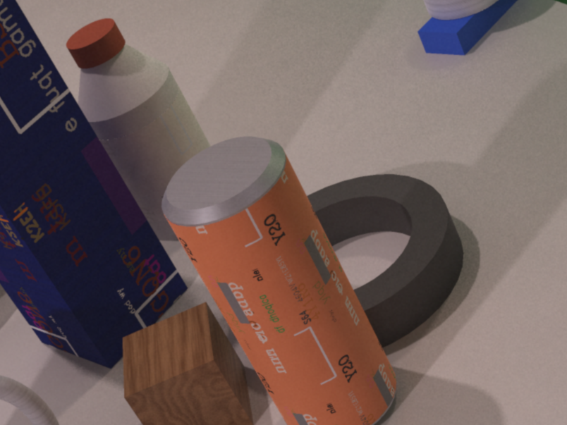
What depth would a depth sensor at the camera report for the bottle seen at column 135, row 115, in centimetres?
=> 65.2 cm
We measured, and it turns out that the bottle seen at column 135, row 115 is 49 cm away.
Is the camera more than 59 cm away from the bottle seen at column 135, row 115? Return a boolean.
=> false
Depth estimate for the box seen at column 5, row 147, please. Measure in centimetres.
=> 42.2 cm
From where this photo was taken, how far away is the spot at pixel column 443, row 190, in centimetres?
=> 47.3 cm
